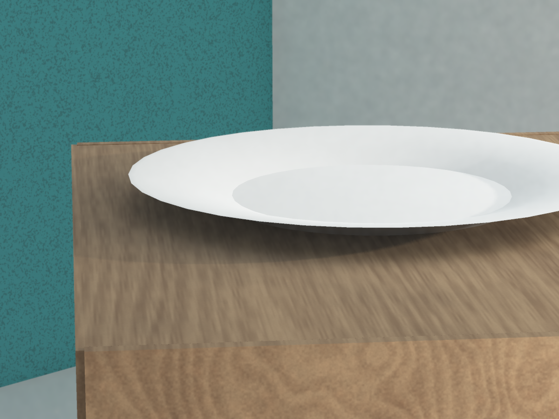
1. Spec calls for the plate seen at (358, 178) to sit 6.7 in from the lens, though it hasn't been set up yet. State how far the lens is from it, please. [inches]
about 44.1 in
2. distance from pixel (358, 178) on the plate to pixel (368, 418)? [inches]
about 11.6 in
